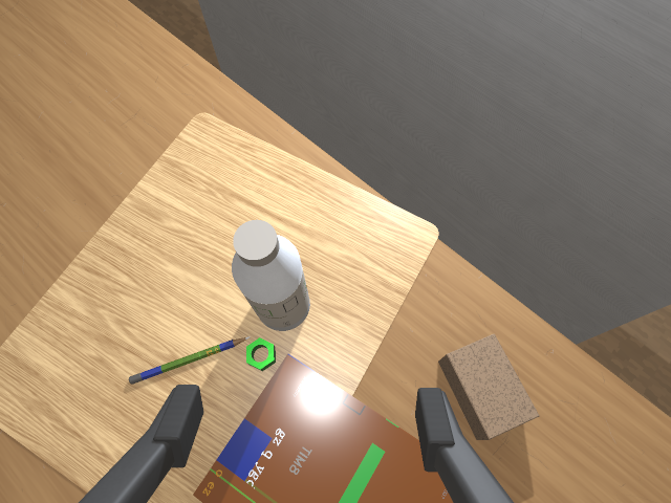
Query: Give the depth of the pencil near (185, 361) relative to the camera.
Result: 44 cm
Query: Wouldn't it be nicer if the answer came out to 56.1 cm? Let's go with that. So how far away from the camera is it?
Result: 44 cm
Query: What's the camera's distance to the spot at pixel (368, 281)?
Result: 47.5 cm
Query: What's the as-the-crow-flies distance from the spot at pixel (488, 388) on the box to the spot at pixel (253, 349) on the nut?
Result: 21.2 cm
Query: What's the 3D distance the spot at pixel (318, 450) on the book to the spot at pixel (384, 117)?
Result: 81.1 cm
